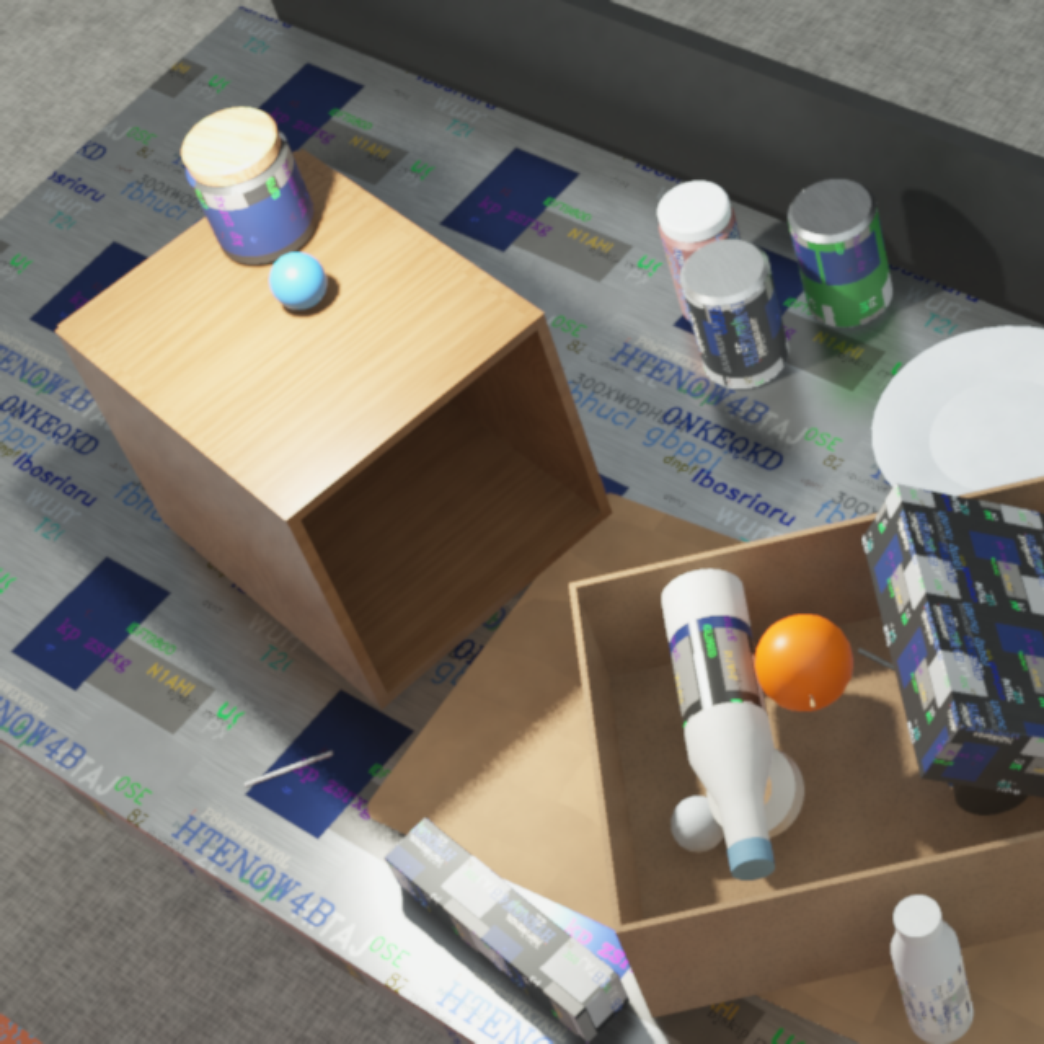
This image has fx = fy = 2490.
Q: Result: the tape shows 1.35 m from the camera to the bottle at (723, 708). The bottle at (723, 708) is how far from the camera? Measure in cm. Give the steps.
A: Distance from the camera ~ 135.0 cm (from the question)
No estimate is needed, so the answer is 135.0 cm.
